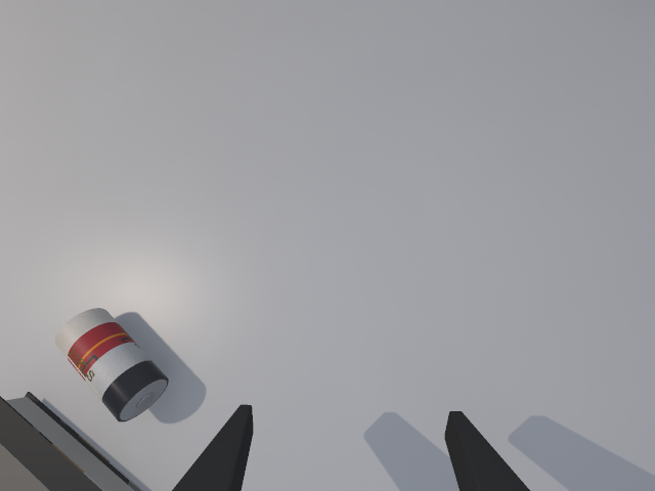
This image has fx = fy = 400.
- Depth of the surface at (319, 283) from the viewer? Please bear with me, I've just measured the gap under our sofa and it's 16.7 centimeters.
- Approximately 19.1 centimeters.
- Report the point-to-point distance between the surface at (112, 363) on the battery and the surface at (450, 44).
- Approximately 22.2 centimeters.
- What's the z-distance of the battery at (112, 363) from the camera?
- Approximately 17.9 centimeters.
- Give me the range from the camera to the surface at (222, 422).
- Approximately 18.8 centimeters.
